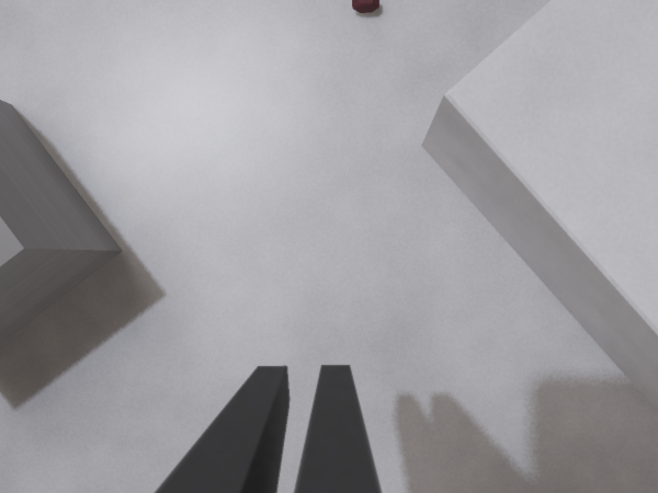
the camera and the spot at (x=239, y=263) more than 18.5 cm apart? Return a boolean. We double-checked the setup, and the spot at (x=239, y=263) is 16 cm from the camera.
false
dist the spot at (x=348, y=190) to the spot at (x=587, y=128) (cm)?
6.5 cm
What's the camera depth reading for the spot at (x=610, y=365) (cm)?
15.4 cm
